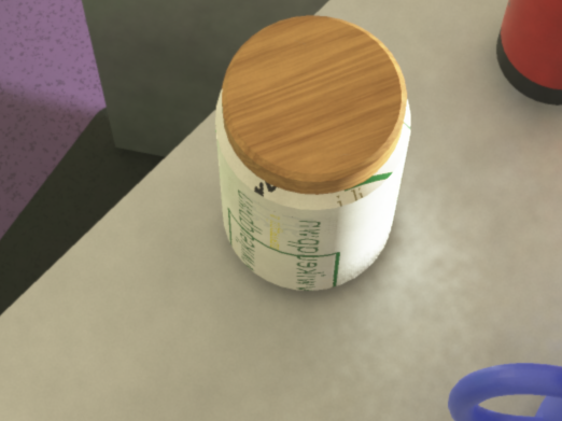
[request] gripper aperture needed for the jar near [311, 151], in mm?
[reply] It measures about 65 millimeters.
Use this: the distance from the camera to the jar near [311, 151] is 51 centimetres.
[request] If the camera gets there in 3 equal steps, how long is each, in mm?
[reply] It works out to 170 millimeters.
